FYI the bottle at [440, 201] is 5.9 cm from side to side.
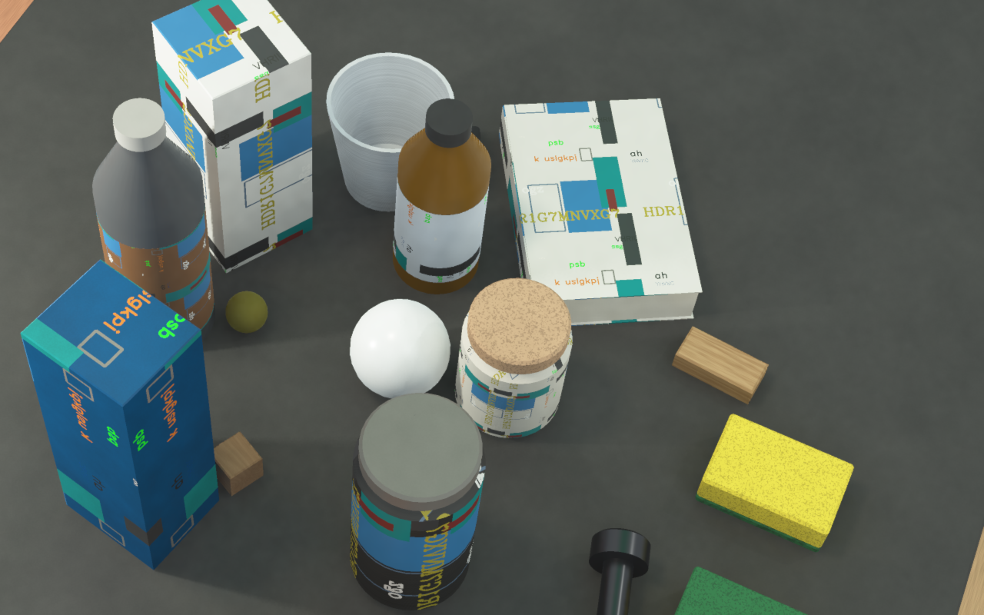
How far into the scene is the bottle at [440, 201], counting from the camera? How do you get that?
True size = 5.9 cm, as given
Edge pixels: (396, 192), (487, 199)
Size in pixels = √((487 - 396)² + (199 - 192)²) = 91 px
Focal length ≈ 1760 px
Distance from the camera = focal length · true size / size in pixels = 1760 · 5.9 / 91 = 114.1 cm
